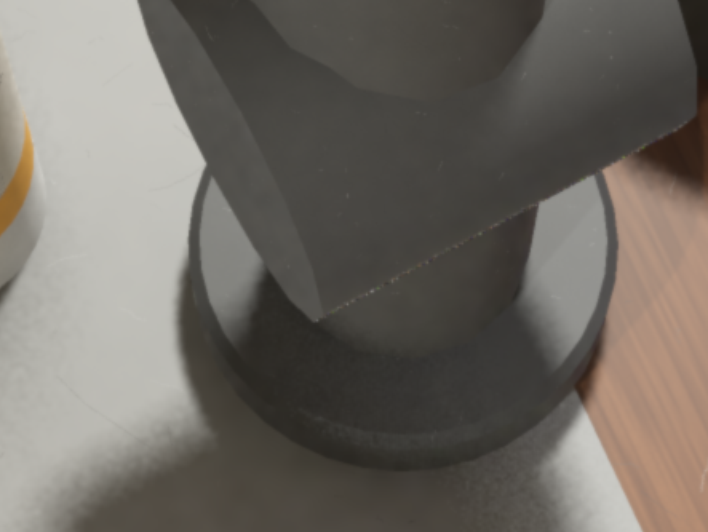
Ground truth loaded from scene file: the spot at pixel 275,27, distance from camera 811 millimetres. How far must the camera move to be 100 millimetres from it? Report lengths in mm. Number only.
711

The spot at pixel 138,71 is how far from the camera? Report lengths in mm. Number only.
1109

